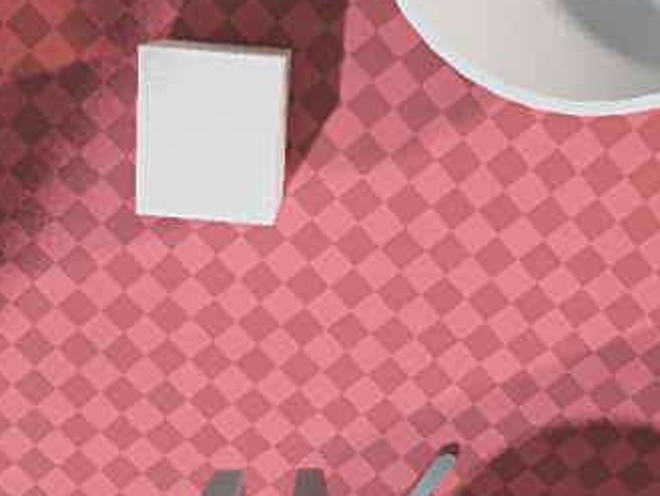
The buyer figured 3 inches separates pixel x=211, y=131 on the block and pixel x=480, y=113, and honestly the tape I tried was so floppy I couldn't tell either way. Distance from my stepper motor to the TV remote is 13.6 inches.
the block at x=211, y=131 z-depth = 7.7 inches
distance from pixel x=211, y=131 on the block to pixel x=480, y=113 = 2.8 inches
